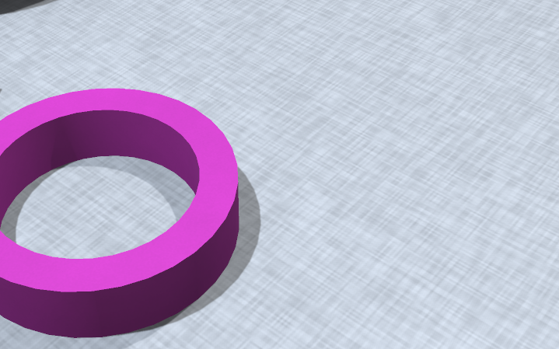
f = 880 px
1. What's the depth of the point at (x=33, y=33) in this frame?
approx. 415mm
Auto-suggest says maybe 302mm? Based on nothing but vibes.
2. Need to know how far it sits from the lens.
approx. 415mm
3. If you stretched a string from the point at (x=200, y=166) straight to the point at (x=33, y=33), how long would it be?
approx. 150mm
